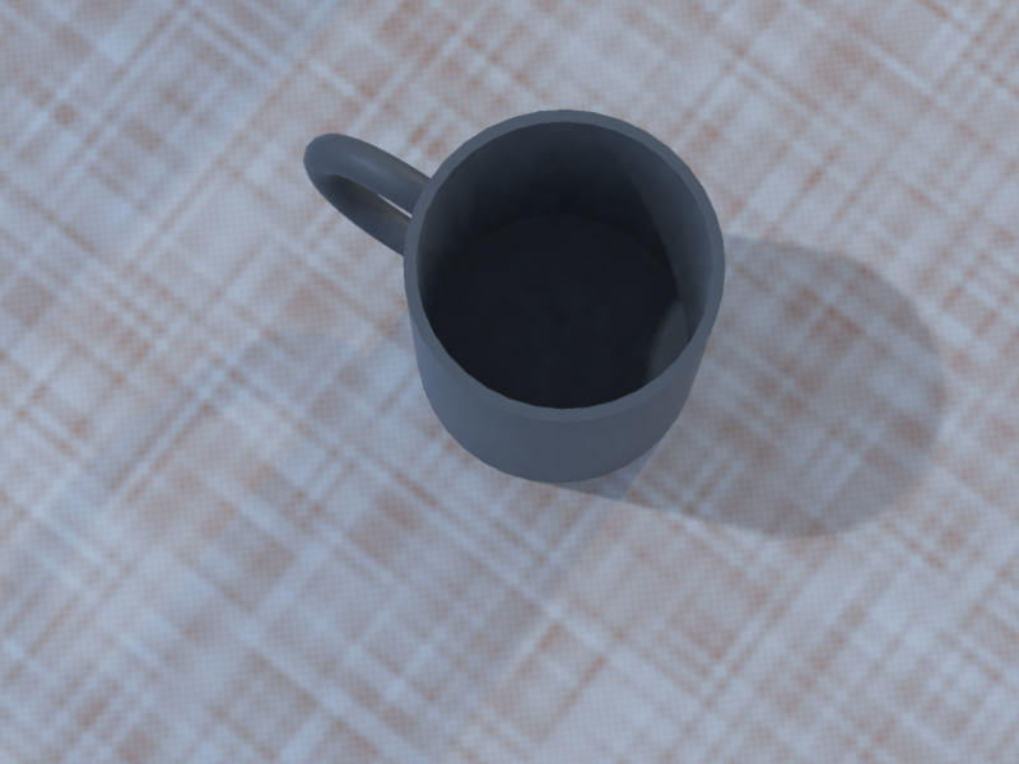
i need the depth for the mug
672 mm.
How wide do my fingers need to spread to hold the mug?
75 mm.
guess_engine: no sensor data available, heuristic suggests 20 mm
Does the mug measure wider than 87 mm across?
Nope.
